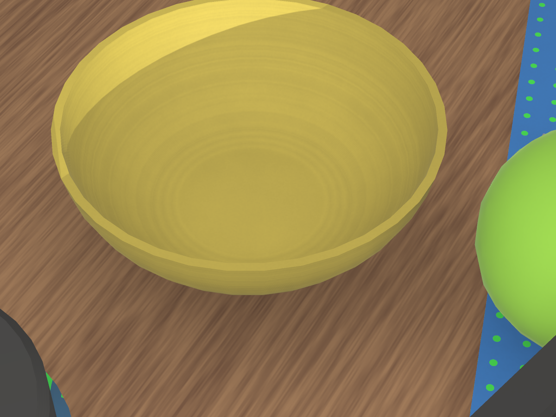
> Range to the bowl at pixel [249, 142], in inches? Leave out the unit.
18.3
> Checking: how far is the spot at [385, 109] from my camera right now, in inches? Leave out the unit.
17.6
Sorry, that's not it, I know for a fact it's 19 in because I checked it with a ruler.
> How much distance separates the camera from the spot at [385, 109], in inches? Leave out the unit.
19
